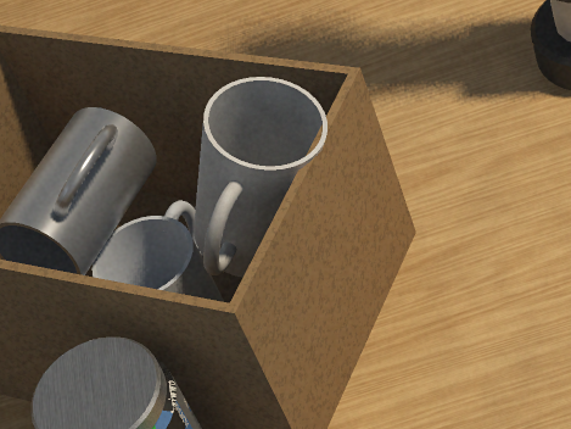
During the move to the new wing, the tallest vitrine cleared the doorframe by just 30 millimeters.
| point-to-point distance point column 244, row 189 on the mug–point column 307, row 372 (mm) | 127 |
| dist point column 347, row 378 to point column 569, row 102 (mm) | 281 |
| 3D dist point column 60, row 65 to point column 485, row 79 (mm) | 324 |
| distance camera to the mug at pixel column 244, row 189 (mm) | 1044 |
